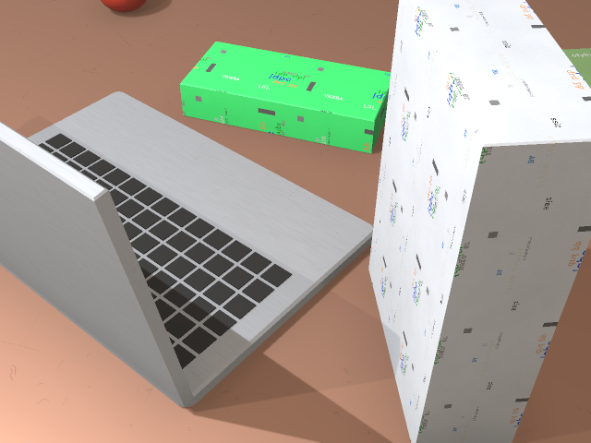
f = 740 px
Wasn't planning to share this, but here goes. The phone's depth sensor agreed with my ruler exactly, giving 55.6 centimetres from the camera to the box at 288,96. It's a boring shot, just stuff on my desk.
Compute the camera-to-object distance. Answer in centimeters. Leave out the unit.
55.6
